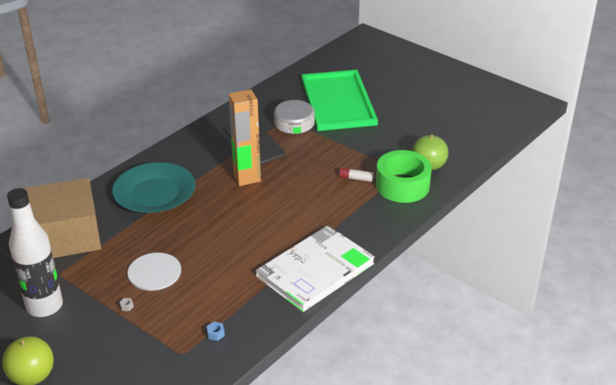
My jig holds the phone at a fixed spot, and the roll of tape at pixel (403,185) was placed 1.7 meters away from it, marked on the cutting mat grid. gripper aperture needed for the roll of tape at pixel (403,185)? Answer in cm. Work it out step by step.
Depth ≈ 170.0 cm, as given
Edges: (376, 173), (430, 178)
Size in pixels = sqrt((430 - 376)^2 + (178 - 173)^2) = 54 px
Focal length ≈ 930 px
Real size = depth * size in pixels / focal length = 170.0 * 54 / 930 = 9.9 cm
